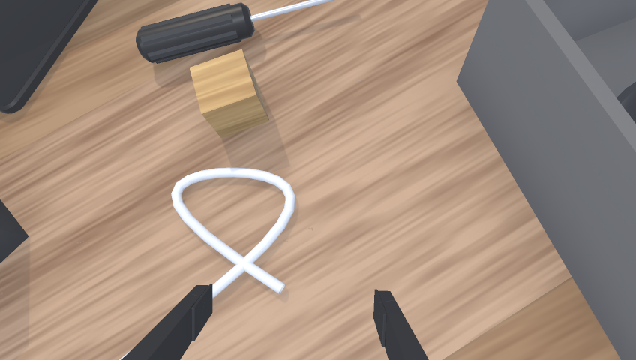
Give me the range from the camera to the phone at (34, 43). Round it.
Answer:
26 cm
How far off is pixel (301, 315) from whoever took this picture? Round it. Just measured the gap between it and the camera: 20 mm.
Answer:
About 20 cm, going by the photo. Is 20 mm a typo?
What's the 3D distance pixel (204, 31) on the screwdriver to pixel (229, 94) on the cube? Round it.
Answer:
6 cm
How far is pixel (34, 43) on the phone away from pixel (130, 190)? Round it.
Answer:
13 cm
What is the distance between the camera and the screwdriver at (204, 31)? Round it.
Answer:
24 cm
